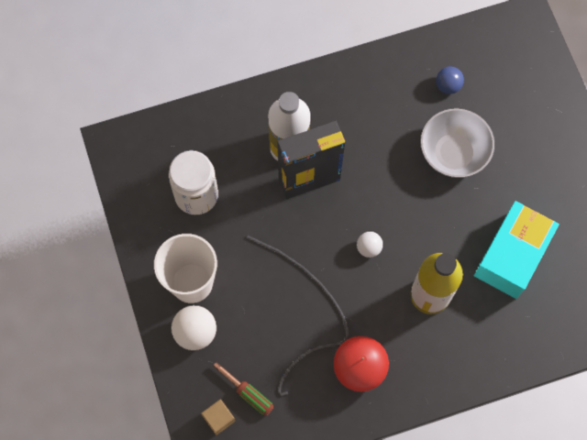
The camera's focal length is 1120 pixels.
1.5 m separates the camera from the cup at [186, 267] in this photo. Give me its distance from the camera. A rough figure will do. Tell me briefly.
The camera sees the cup at [186, 267] at a depth of 1.5 m.
